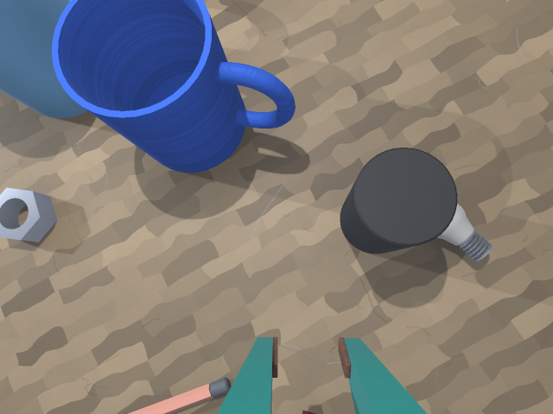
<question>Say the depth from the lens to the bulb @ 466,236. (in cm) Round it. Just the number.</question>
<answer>22</answer>
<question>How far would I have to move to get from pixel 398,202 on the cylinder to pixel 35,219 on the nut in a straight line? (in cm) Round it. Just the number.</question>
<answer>22</answer>
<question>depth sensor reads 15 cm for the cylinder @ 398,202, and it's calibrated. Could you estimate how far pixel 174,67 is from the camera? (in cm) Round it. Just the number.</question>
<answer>23</answer>
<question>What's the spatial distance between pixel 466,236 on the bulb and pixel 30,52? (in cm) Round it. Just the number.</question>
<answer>24</answer>
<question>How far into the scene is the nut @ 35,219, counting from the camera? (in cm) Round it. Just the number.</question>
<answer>22</answer>
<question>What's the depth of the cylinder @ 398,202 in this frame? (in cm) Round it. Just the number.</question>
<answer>15</answer>
